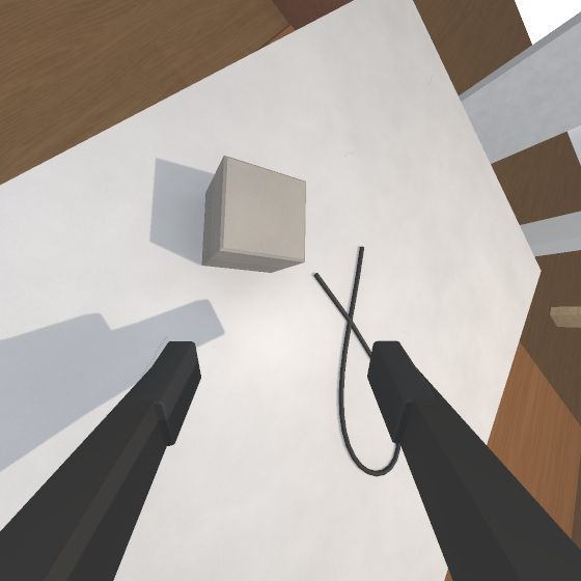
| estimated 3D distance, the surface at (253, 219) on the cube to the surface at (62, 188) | 85 millimetres |
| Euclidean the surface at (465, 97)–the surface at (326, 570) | 2390 millimetres |
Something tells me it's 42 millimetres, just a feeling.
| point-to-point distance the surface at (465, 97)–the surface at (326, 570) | 2390 millimetres |
